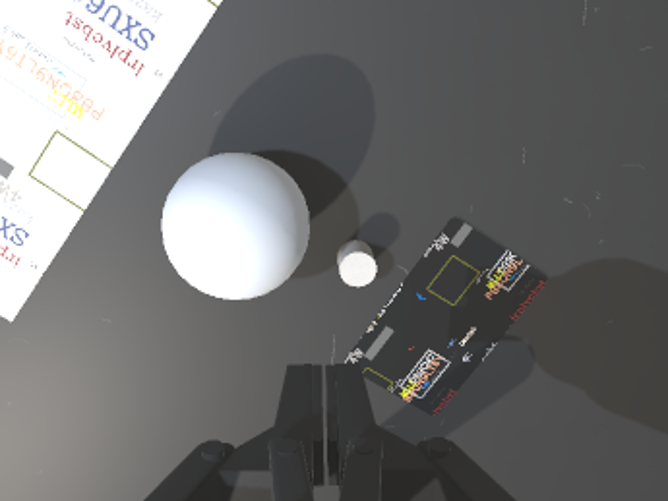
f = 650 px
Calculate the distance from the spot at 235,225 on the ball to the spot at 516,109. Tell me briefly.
About 12.8 centimetres.

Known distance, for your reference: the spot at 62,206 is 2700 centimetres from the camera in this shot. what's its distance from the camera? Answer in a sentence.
About 27.2 centimetres, going by the photo. Is 2700 centimetres a typo?

